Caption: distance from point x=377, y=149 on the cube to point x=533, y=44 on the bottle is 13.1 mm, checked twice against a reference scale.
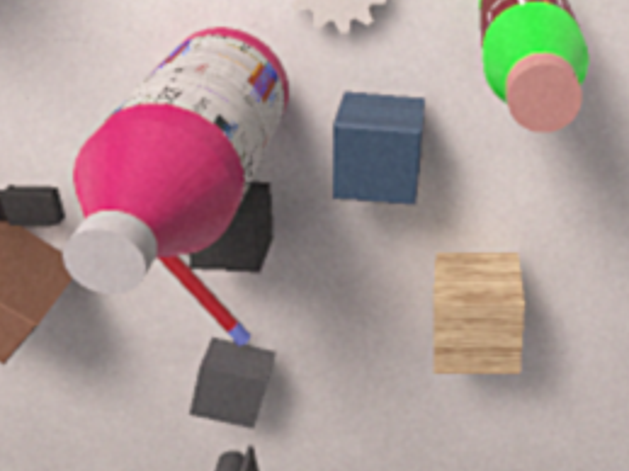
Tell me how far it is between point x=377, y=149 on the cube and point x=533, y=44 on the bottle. 13.1 mm can't be right. It looks like about 13.1 cm.
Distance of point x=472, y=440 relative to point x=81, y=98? It's about 36.5 cm.
